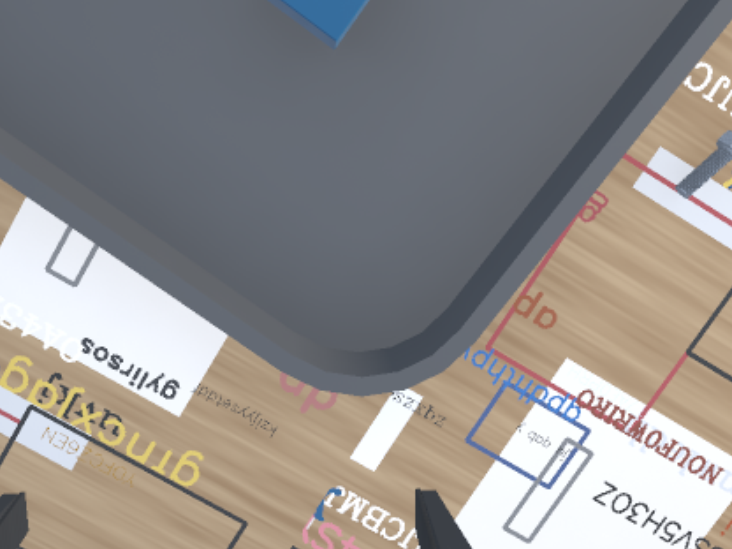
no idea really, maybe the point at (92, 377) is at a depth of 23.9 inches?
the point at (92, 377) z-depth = 10.9 inches.
